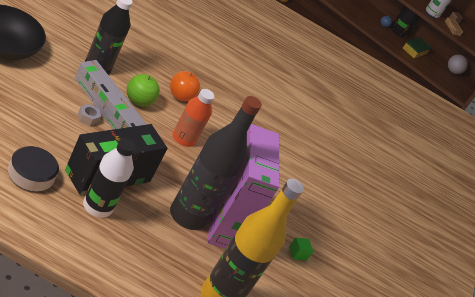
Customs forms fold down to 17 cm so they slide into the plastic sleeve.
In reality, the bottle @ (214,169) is 8 cm wide.
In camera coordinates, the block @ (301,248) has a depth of 170 cm.
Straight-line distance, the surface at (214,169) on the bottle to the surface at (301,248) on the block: 27 cm.
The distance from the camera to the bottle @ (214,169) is 156 cm.
